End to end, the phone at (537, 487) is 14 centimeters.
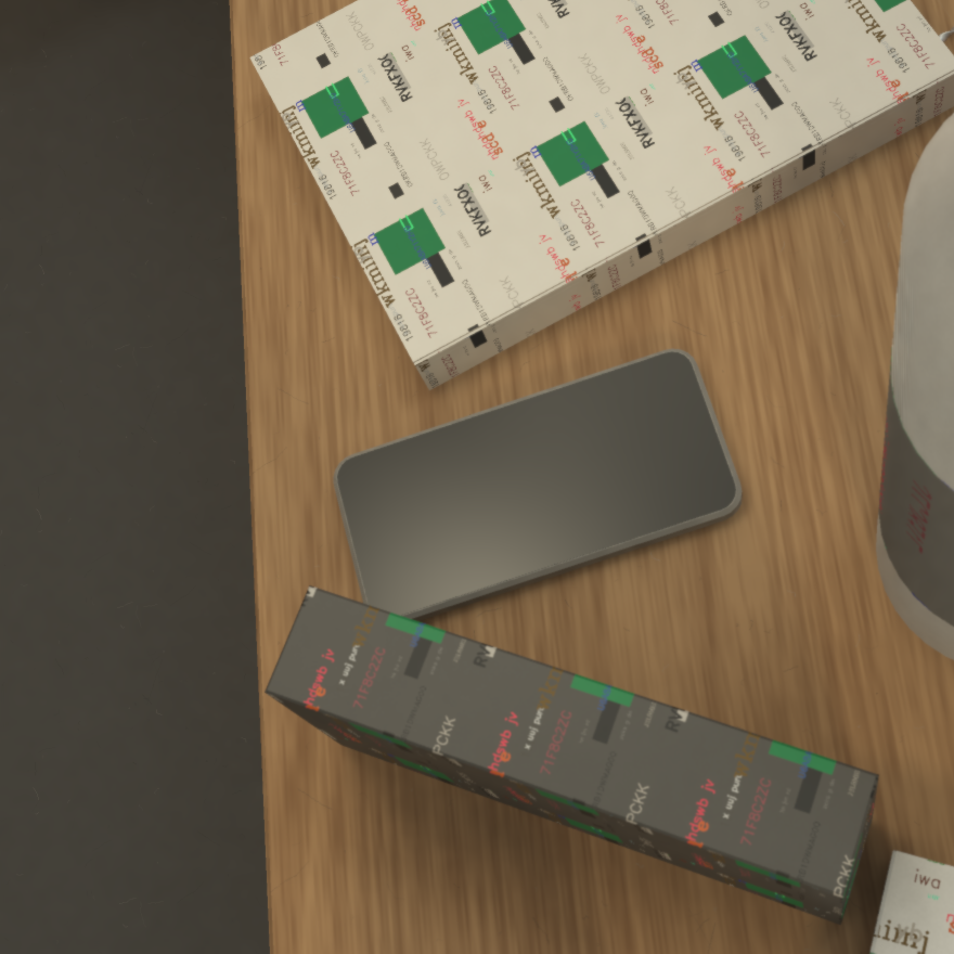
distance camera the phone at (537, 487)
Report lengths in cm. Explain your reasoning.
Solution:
Actual span = 14.0 cm (as stated)
Endpoints: (350, 549), (719, 426)
Span in the image = sqrt((719 - 350)**2 + (549 - 426)**2) = 389 px
Focal length ~ 1640 px
Depth = focal length * actual span / span in the image = 1640 * 14.0 / 389 = 59.0 cm
